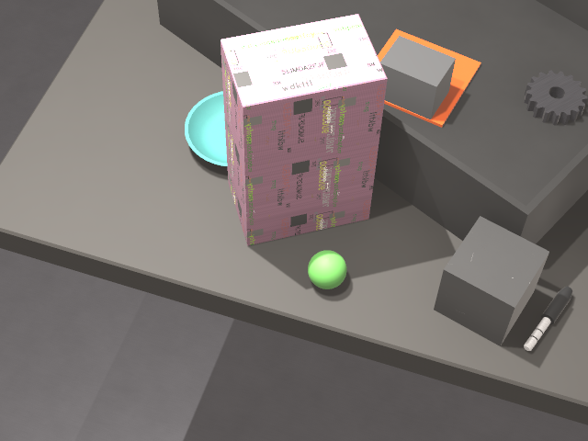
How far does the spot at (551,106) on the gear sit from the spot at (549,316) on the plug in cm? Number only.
19.8
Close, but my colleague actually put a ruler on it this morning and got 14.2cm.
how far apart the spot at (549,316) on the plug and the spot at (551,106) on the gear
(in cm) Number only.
14.2
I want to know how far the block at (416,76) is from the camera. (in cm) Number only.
59.8
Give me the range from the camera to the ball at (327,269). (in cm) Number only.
53.8
